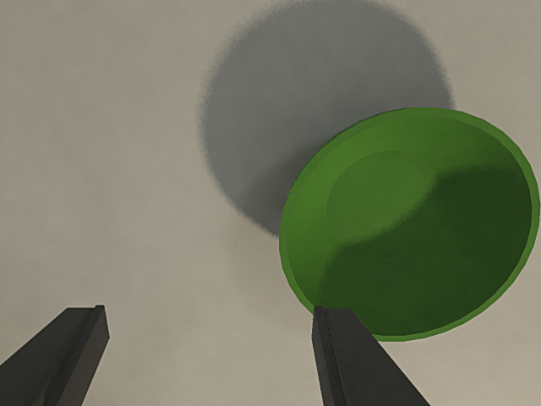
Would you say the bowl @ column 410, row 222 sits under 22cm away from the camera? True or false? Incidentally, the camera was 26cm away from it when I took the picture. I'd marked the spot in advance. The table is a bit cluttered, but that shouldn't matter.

False.

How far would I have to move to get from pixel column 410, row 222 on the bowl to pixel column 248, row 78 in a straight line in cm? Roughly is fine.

12

